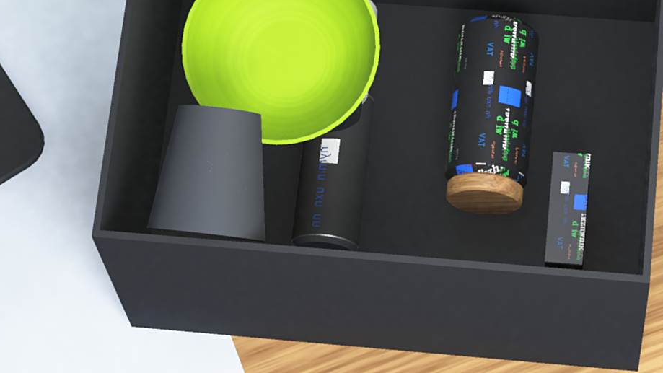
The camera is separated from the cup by 1.97 m.
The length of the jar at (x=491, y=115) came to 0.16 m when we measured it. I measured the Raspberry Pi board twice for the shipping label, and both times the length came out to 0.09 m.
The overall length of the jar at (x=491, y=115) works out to 0.16 m.
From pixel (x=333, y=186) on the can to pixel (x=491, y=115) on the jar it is 0.14 m.
